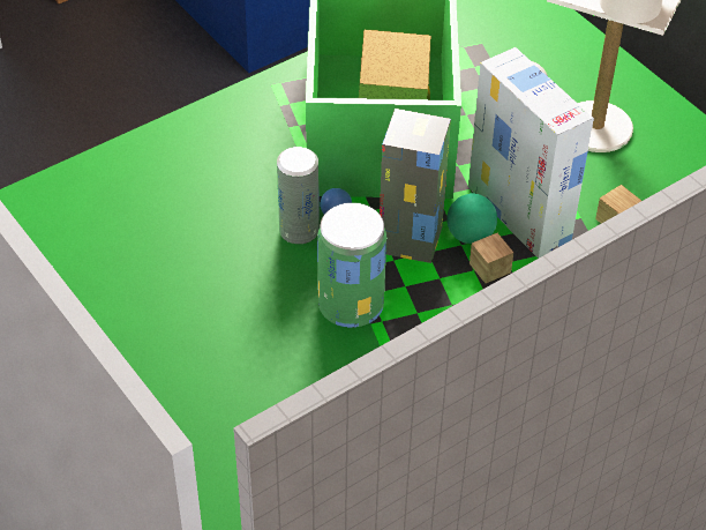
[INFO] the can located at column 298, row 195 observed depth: 194 cm
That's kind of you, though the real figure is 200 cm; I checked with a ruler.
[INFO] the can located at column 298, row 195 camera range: 200 cm
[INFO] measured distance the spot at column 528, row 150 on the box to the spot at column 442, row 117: 13 cm
